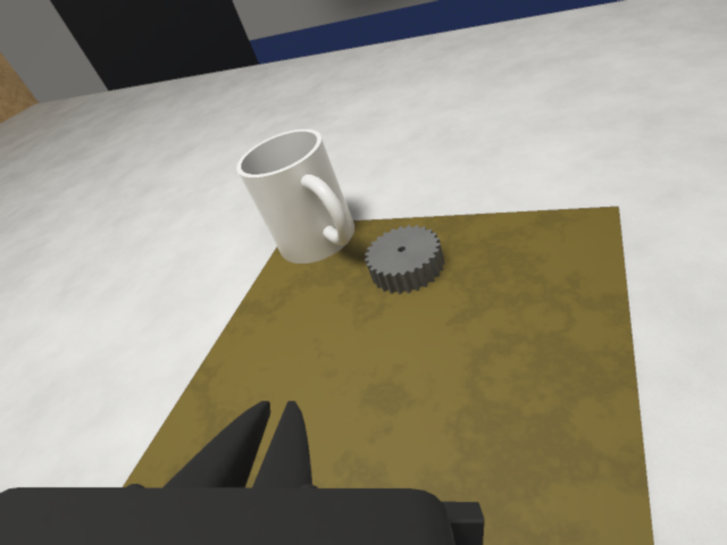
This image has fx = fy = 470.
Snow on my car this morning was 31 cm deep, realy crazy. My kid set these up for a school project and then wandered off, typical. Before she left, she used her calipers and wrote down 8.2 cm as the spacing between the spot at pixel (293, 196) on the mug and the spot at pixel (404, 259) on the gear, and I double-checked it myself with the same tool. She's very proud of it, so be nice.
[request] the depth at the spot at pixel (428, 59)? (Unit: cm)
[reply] 57.6 cm
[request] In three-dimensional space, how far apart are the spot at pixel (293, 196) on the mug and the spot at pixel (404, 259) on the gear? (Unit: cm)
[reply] 8.2 cm
